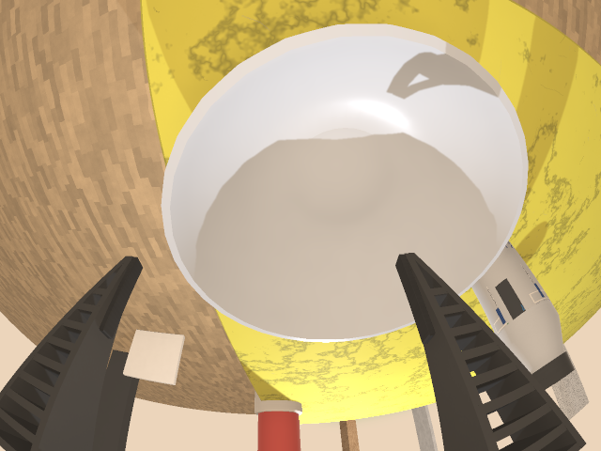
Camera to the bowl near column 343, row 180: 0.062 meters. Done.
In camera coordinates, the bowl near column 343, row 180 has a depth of 0.062 meters.
